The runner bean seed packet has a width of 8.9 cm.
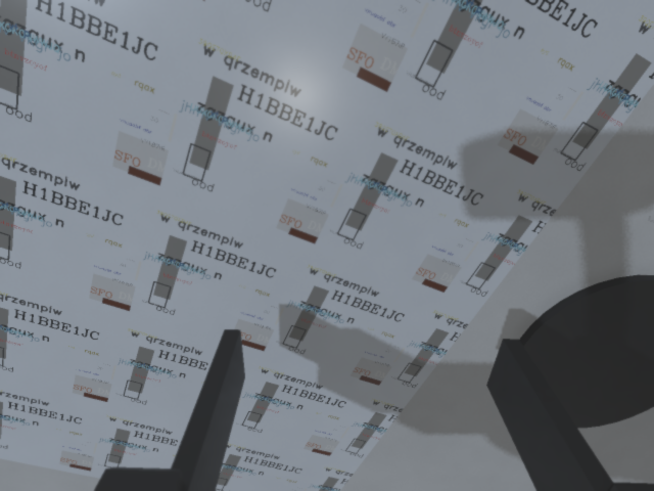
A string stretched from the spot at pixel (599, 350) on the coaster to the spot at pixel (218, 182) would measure 17.6 cm.
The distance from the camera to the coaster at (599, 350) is 16 cm.
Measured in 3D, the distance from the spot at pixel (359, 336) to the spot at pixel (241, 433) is 8.5 cm.
